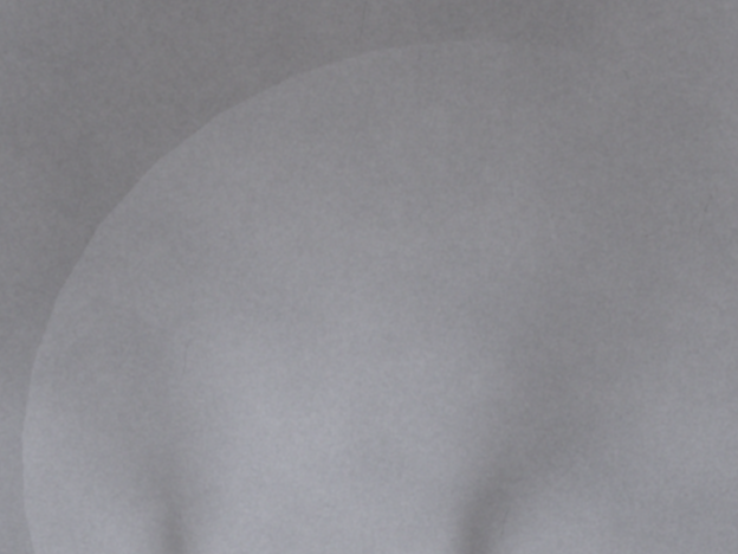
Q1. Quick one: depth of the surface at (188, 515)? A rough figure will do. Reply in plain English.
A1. Roughly 0.13 meters from the viewpoint.

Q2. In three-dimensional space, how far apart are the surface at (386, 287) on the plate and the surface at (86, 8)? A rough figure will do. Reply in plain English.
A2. ~0.06 meters

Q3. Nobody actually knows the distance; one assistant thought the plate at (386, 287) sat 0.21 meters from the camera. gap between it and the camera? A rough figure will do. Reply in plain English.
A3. Looks like 0.13 meters.

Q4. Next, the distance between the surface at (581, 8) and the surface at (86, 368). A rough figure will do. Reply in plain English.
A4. Approximately 0.1 meters.

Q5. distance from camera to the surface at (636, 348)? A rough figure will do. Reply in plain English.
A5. Its depth is about 0.13 meters.

